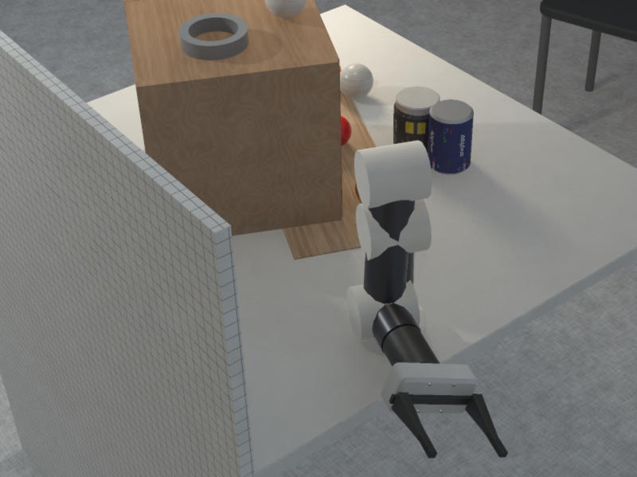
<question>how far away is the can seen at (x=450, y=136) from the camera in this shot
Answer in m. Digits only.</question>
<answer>1.9</answer>
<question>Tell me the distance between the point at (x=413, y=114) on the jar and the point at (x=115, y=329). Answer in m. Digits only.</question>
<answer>0.66</answer>
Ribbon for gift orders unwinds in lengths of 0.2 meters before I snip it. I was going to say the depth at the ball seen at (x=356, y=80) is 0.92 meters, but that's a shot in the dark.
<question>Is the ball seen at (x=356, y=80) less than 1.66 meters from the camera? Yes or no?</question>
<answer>No.</answer>
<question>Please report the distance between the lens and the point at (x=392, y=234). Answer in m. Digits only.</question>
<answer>1.49</answer>
